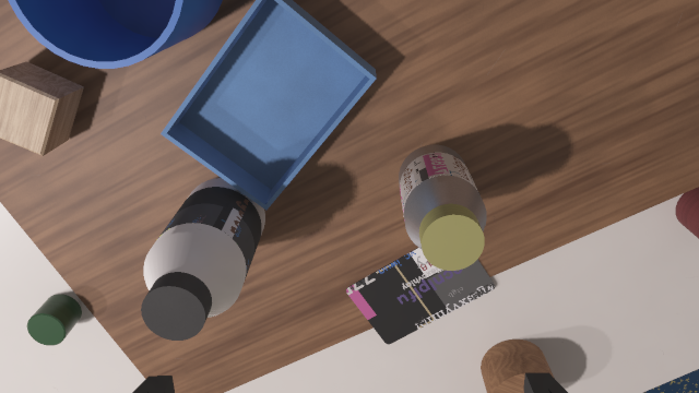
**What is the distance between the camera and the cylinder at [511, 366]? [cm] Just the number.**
38.6

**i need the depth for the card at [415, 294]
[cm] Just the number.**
39.4

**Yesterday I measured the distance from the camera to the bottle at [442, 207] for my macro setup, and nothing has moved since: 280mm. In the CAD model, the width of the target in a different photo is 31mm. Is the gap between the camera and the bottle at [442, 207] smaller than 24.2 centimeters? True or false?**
False.

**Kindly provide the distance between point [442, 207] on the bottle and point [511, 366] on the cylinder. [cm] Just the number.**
15.7

